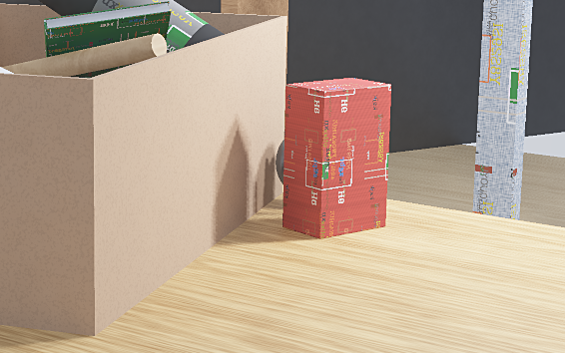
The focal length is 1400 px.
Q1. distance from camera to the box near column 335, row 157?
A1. 1523 mm

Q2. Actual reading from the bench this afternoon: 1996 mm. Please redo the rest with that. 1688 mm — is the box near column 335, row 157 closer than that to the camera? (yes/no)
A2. no

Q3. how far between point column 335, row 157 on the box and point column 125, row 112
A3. 478 mm

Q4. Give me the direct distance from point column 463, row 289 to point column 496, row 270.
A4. 108 mm

